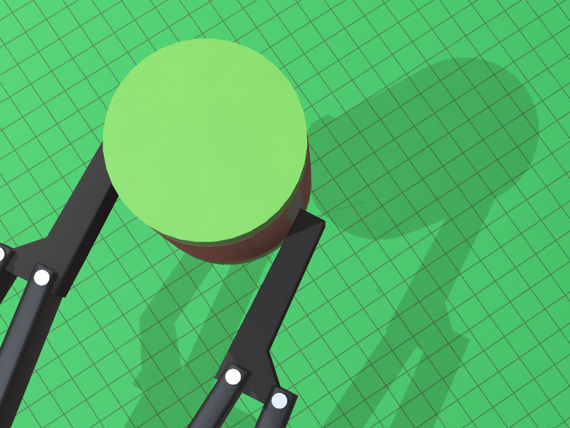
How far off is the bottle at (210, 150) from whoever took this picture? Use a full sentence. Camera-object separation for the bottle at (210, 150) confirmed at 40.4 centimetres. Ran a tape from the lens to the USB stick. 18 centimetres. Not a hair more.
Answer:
Measured from the camera, the bottle at (210, 150) is 40.4 centimetres away.
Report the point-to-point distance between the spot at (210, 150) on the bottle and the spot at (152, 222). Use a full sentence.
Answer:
In the real scene, the spot at (210, 150) on the bottle and the spot at (152, 222) are separated by 2.4 centimetres, point to point.
